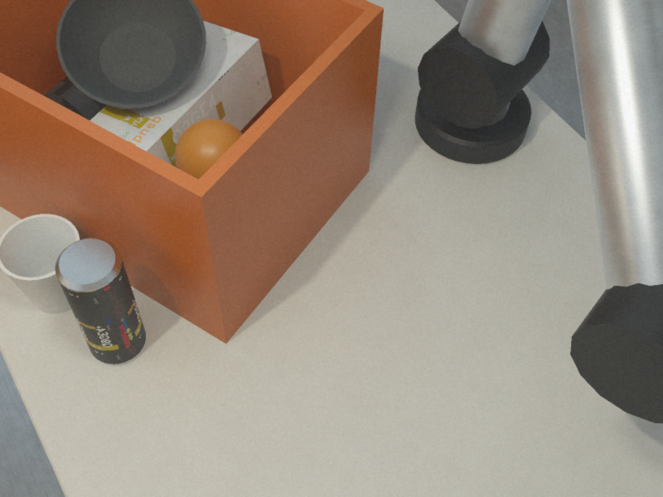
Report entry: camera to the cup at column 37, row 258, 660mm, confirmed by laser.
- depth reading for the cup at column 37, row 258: 660mm
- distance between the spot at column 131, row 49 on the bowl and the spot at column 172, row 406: 275mm
